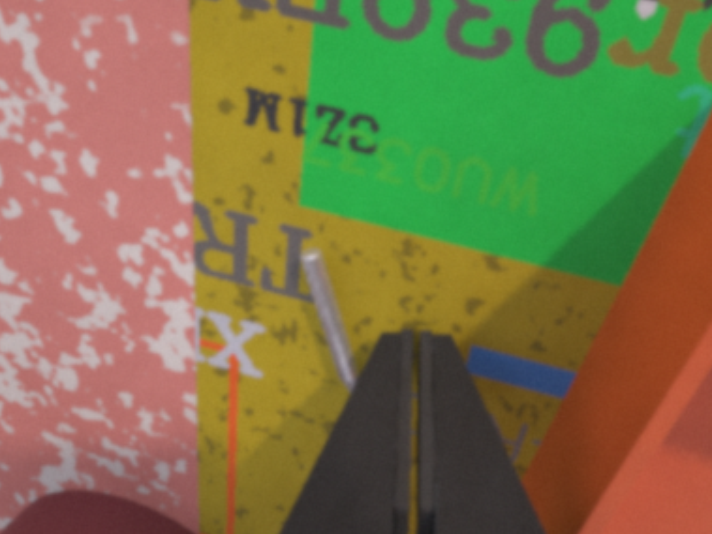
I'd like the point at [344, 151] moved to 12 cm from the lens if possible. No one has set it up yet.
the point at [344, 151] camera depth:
10 cm
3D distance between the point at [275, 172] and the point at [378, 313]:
3 cm
